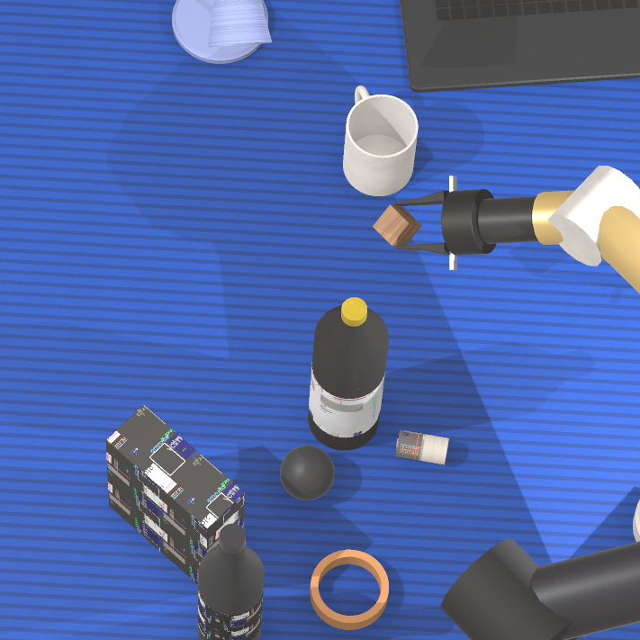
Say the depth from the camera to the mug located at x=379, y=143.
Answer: About 4.59 m.
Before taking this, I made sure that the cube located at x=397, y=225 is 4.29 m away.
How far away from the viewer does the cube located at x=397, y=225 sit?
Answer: 4.29 m.
